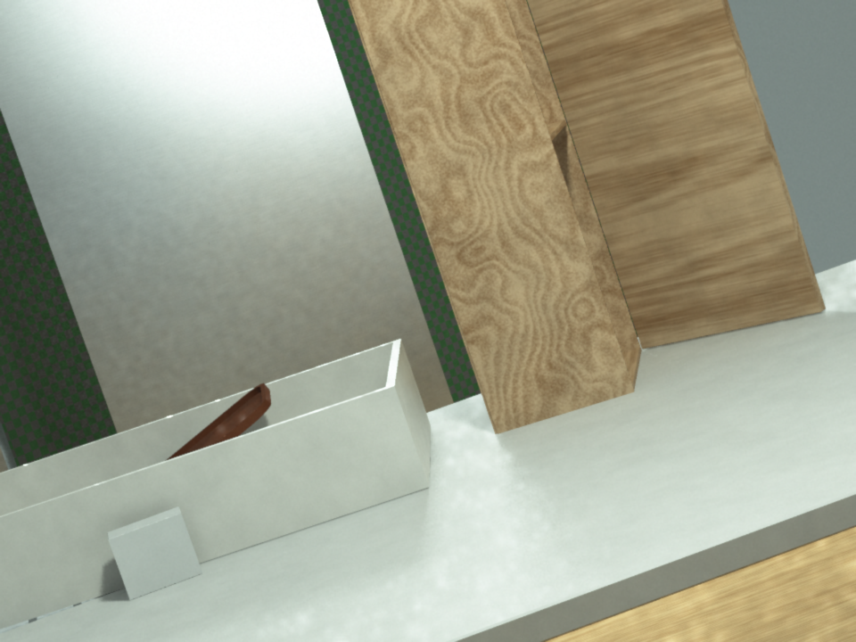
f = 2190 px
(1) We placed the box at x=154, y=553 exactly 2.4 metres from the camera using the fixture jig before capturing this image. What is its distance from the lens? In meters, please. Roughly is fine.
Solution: 2.4 metres
